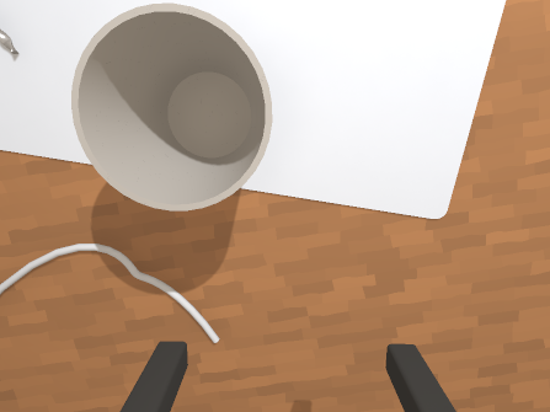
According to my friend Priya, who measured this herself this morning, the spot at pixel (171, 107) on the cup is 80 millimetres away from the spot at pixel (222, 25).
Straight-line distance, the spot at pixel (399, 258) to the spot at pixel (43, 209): 210 millimetres.
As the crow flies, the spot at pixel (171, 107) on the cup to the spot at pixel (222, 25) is 80 millimetres.
